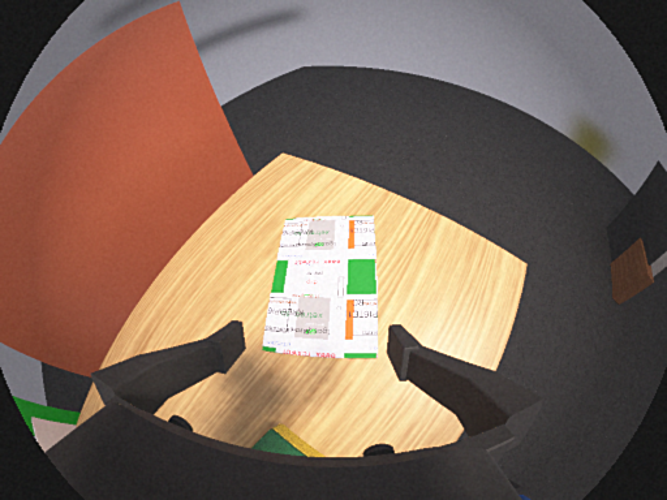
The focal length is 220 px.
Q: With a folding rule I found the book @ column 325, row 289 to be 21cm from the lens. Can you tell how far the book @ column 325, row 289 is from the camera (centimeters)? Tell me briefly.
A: The depth is 21cm.
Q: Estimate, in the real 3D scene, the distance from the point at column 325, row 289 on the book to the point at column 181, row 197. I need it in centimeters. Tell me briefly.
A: I get 41.7cm.
